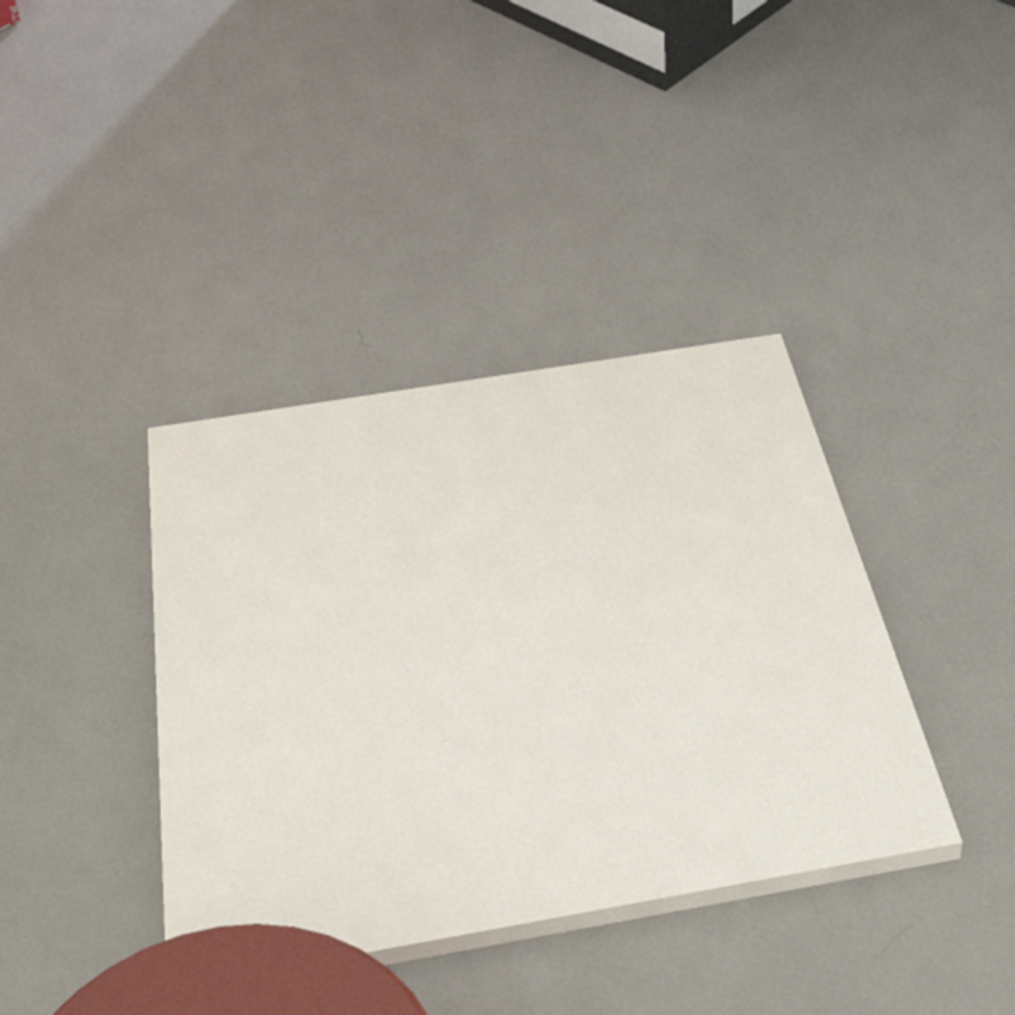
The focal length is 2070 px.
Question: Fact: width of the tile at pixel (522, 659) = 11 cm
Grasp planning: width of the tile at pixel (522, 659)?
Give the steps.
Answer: Actual span ≈ 11.0 cm (as stated)
No estimate is needed, so the answer is 11.0 cm.
